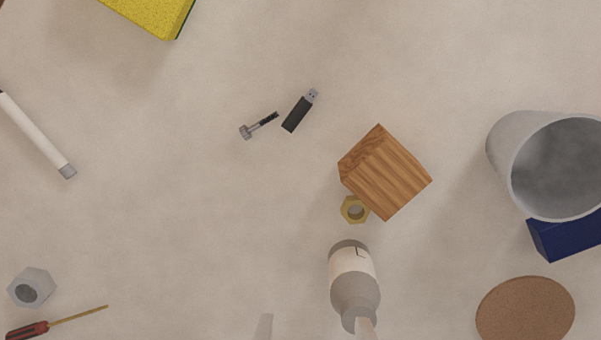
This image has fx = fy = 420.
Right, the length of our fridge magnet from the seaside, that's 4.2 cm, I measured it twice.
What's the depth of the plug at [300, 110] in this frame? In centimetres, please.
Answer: 37.9
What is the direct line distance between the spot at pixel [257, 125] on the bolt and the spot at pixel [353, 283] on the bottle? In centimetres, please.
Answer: 16.7
